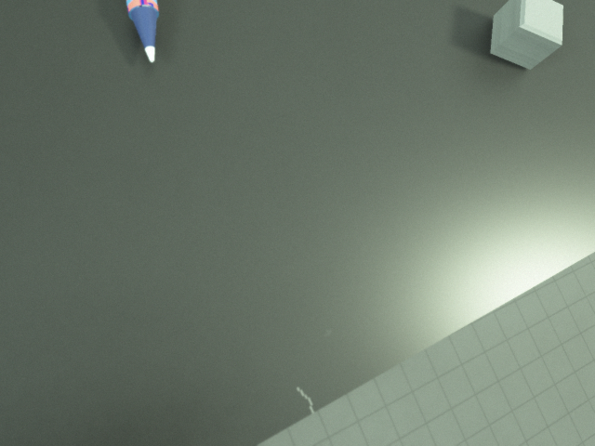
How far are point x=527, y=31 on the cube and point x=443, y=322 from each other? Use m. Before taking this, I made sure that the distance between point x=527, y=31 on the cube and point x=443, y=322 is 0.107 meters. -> 0.107 meters
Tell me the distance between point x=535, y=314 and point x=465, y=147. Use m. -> 0.061 meters
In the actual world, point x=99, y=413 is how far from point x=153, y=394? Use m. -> 0.013 meters
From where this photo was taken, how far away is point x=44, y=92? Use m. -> 0.14 meters
